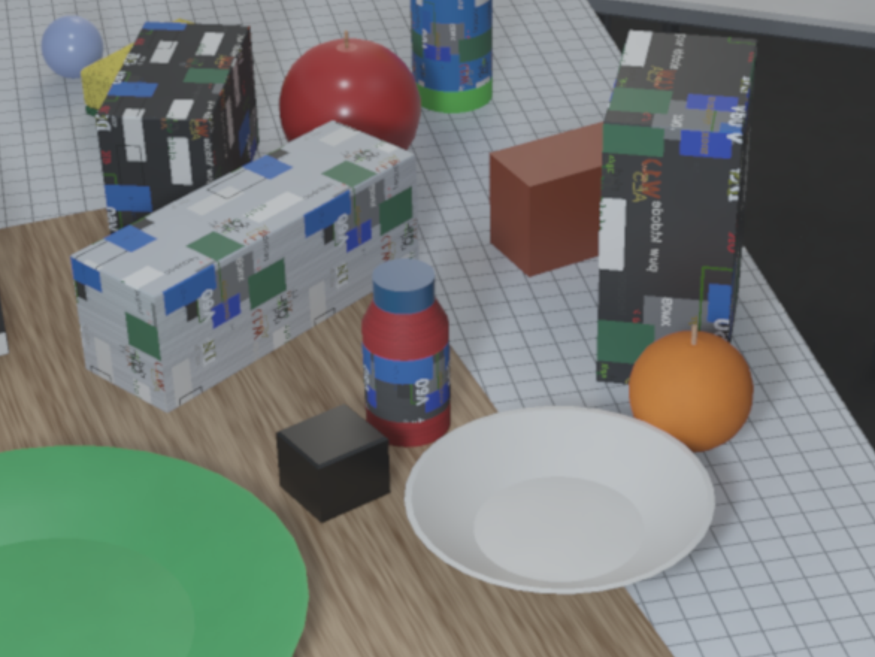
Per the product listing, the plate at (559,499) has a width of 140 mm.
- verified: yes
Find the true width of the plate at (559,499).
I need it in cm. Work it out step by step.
Physical size ≈ 14.0 cm (given)
So the width is 14.0 cm.
